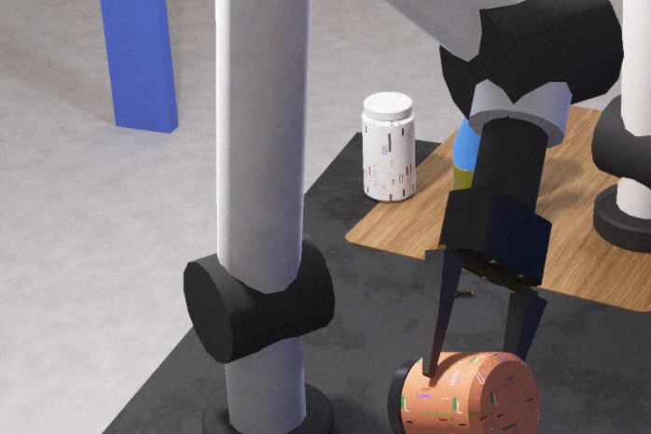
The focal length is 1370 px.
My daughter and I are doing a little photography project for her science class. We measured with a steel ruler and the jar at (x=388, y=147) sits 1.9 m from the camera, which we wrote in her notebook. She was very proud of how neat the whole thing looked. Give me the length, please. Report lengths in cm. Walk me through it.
Depth = 190.0 cm (given)
Endpoints: (388, 92), (388, 202)
Span in pixels = 202 - 92 = 110 px
Physical span = depth * span in pixels / focal length = 190.0 * 110 / 1370 = 15.3 cm
